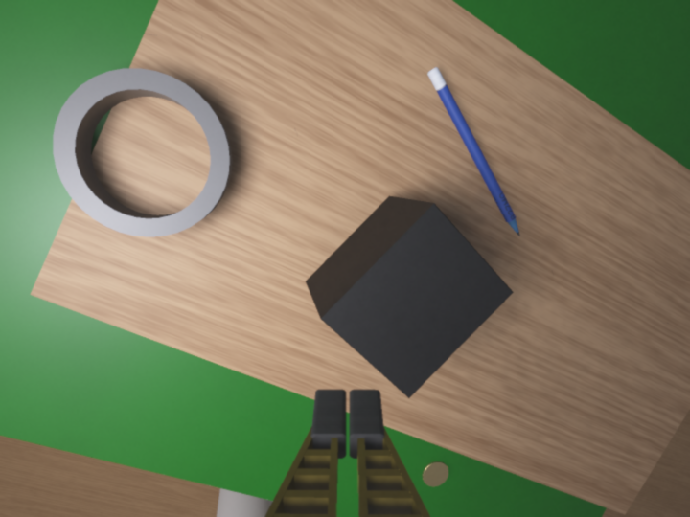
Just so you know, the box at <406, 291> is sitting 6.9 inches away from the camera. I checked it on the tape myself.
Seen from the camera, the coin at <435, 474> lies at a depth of 10.8 inches.
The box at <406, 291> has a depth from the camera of 6.9 inches.
